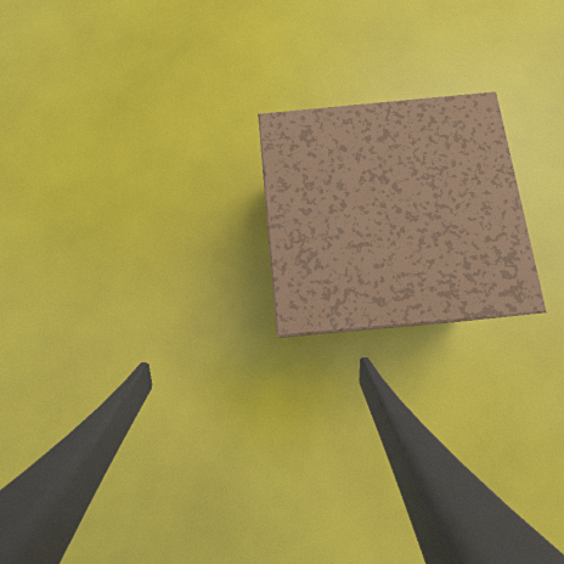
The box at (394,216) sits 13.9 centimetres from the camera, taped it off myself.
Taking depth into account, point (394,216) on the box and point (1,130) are 26.1 centimetres apart.
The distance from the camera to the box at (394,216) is 13.9 centimetres.
